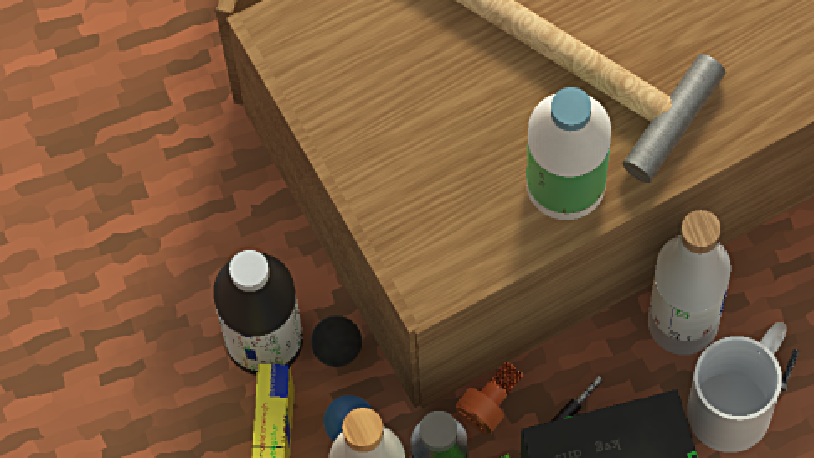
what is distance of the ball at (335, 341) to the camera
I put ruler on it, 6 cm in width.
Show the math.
Real span ≈ 6.0 cm (given)
Edges: (310, 341), (360, 341)
Span in pixels = 360 - 310 = 50 px
Focal length ≈ 3080 px
Distance from the camera = focal length · real span / span in pixels = 3080 · 6.0 / 50 = 369.6 cm
